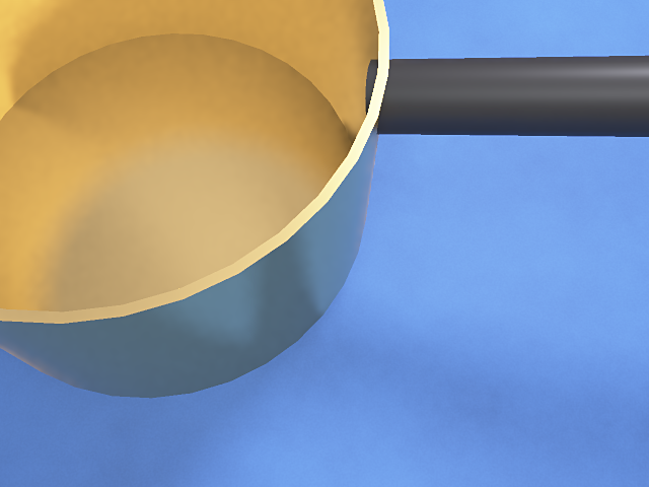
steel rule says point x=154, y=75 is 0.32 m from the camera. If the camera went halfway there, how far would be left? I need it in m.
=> It works out to 0.16 metres.
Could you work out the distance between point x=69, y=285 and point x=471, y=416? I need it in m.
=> It comes to 0.158 metres.
